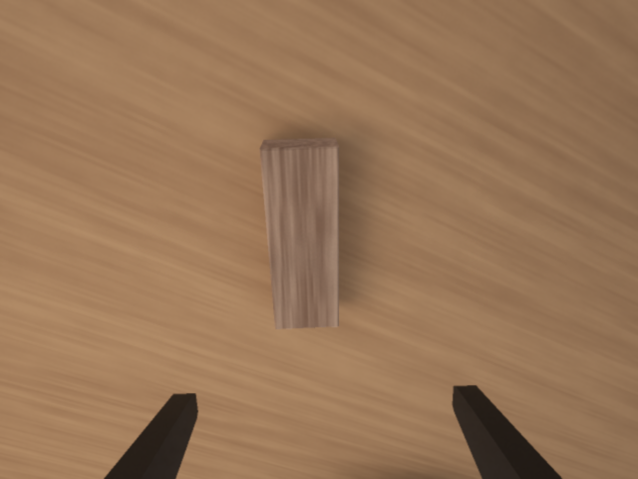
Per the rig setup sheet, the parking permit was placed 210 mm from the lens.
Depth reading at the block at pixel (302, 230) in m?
0.179 meters.
